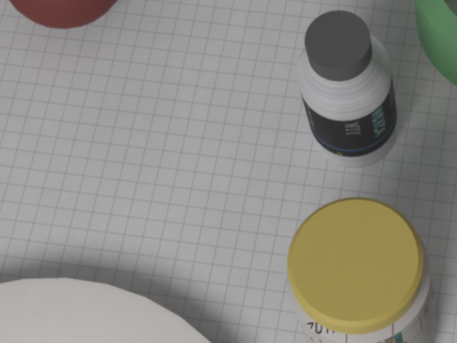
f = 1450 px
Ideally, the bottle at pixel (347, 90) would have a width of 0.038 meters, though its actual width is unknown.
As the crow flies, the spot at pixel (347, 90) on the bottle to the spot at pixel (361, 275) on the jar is 0.102 meters.
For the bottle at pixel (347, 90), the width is 0.043 meters.
